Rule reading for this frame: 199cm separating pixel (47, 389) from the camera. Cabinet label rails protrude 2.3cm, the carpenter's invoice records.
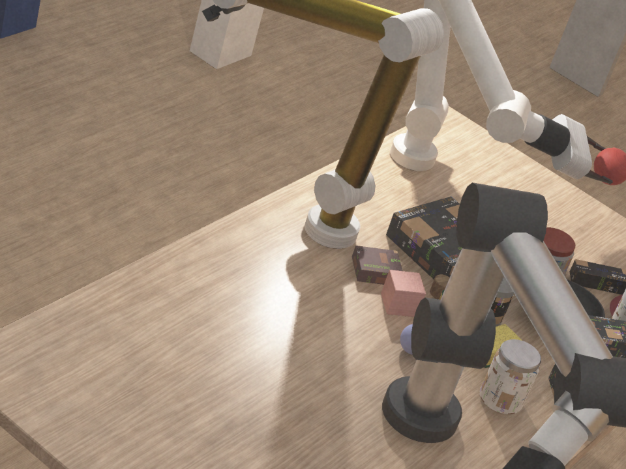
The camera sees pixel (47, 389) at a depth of 199cm.
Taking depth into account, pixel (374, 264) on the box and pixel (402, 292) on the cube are 9cm apart.
